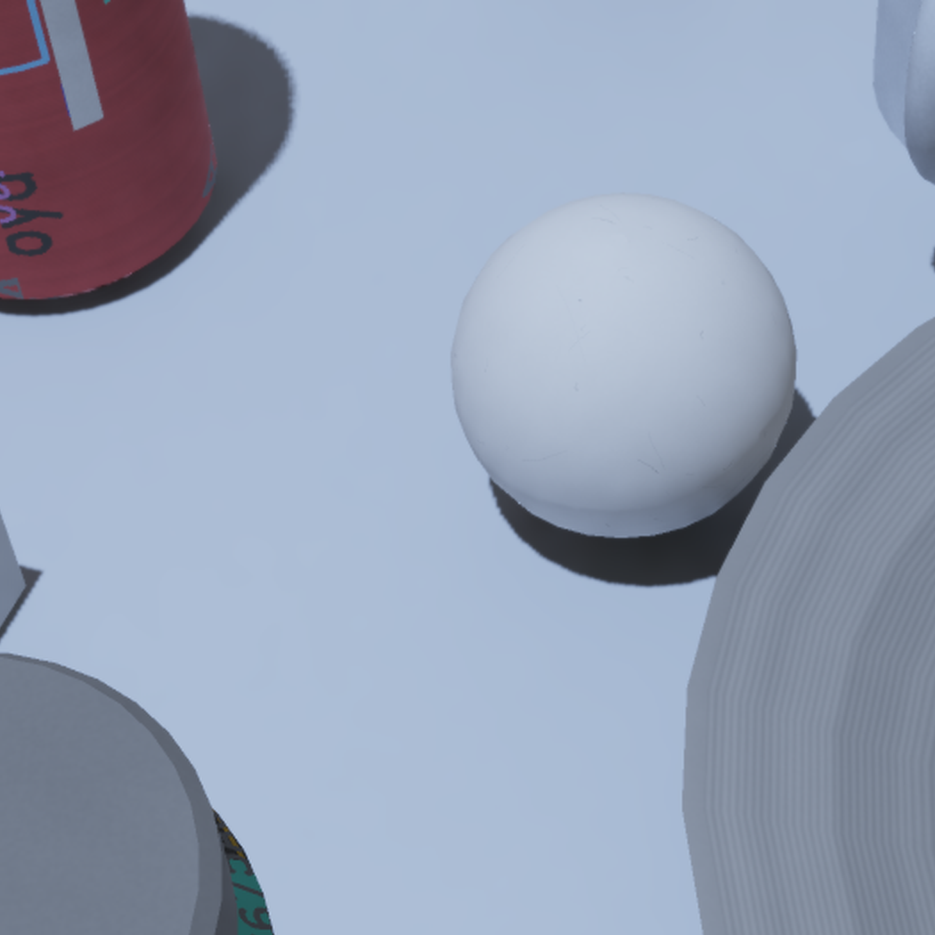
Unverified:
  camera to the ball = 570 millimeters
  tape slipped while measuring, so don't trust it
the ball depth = 365 millimeters
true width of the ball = 55 millimeters
